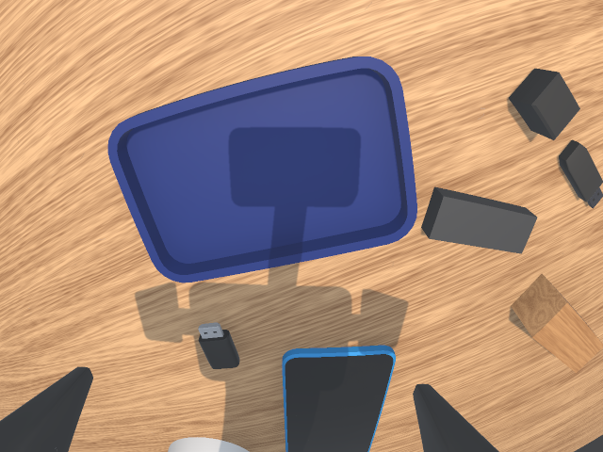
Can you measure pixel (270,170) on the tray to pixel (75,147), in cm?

10.7 centimetres

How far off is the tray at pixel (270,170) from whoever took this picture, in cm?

17.4 centimetres

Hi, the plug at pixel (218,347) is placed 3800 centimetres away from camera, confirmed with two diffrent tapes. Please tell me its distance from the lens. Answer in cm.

Roughly 21.5 centimetres. The 3800 centimetres figure must have the wrong number or unit.

